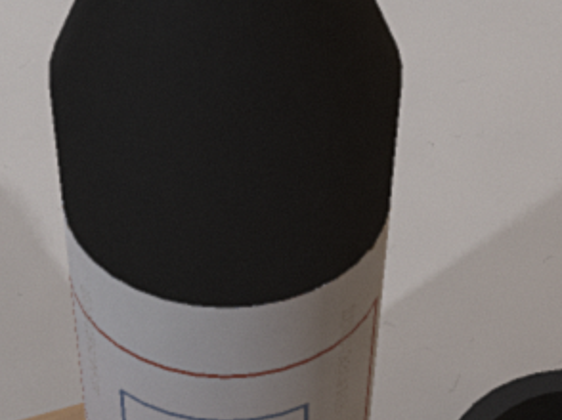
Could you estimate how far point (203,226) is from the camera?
The camera is 320 mm from point (203,226).
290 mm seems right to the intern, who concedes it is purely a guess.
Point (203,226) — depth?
Roughly 320 mm from the viewpoint.
